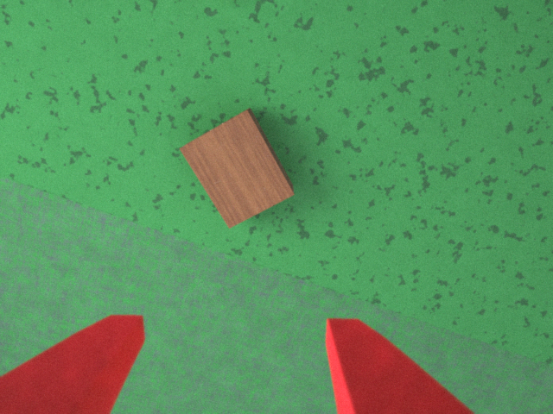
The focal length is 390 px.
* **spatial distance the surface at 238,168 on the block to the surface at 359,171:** 10 centimeters
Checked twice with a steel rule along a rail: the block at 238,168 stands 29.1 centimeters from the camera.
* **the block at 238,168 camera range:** 29.1 centimeters
